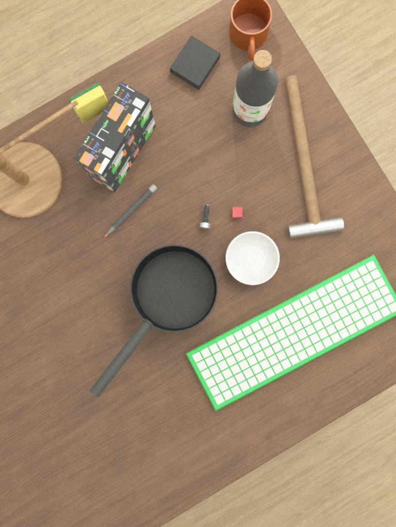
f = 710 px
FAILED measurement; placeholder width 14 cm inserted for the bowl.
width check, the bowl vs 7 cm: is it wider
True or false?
true
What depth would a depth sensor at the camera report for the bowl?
approximately 147 cm
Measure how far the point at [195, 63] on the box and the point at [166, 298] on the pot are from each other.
approximately 49 cm
